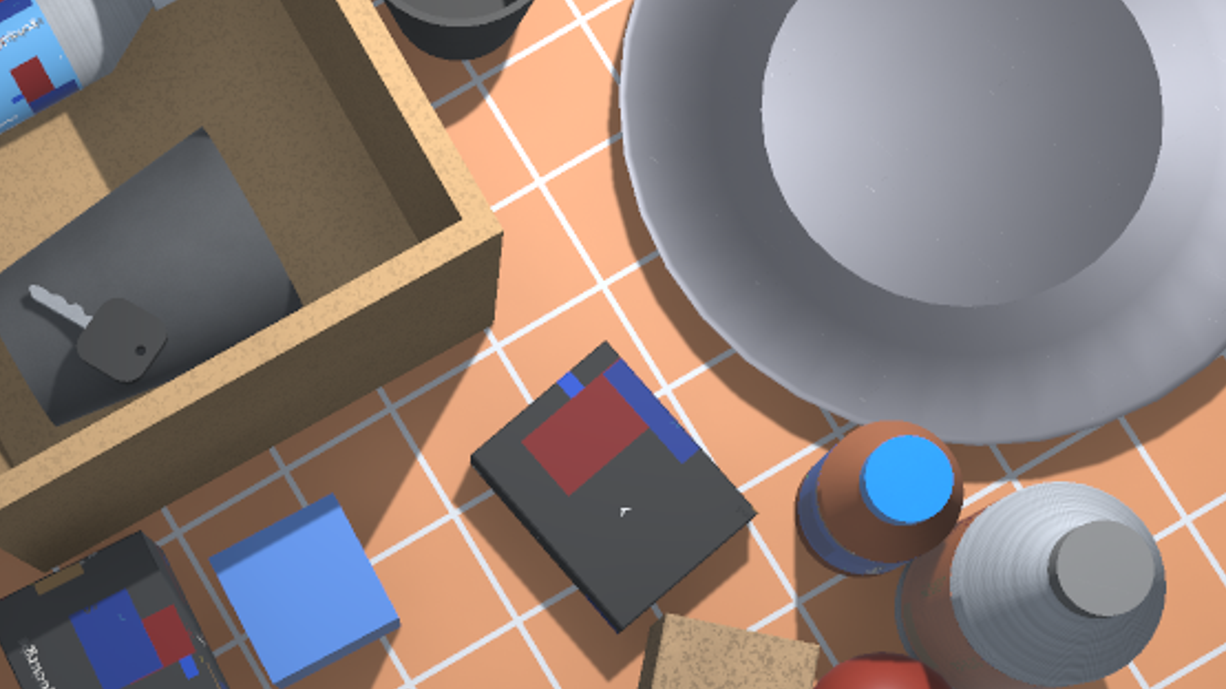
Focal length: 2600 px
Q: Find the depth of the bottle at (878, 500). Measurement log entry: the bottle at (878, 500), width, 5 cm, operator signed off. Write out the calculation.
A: Physical size ≈ 5.0 cm (as stated)
Edge pixels: (831, 449), (925, 551)
Size in pixels = √((925 - 831)² + (551 - 449)²) = 139 px
Distance from the camera = focal length × physical size / size in pixels = 2600 × 5.0 / 139 = 93.5 cm
